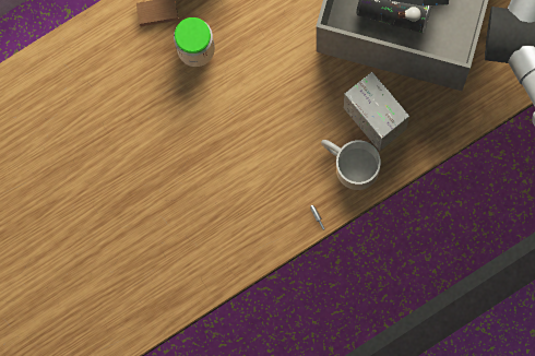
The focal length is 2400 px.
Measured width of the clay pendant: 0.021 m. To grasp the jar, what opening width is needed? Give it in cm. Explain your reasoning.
Distance from the camera: about 399.7 cm
Opposite edges: (175, 47), (212, 36)
Apparent span = sqrt((212 - 175)^2 + (47 - 36)^2) = 39 px
True span = distance from the camera * apparent span / focal length = 399.7 * 39 / 2400 = 6.5 cm
